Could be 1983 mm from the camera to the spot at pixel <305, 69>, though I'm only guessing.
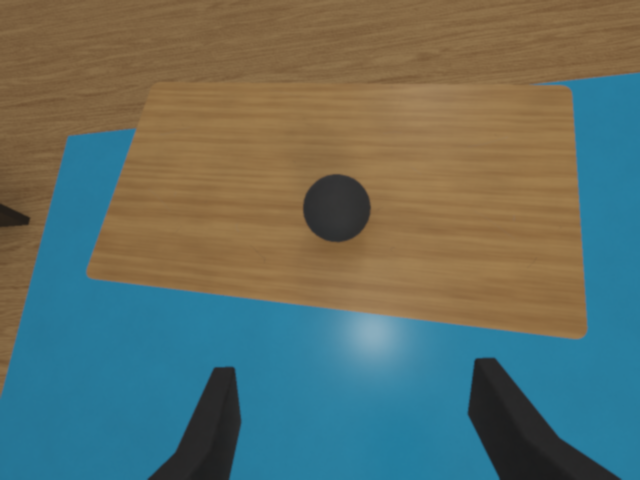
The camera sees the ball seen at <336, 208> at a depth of 358 mm.
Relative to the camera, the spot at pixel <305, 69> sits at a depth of 1564 mm.
